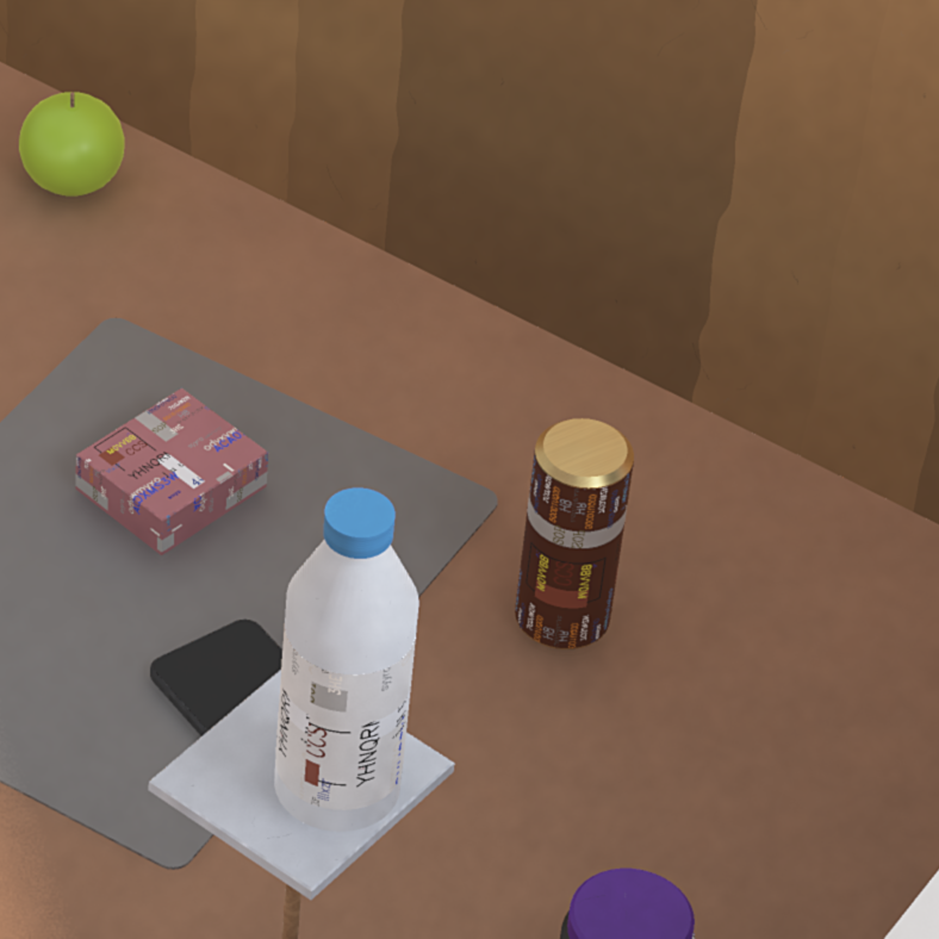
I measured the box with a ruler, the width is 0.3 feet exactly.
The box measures 0.3 feet across.
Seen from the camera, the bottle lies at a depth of 6 feet.
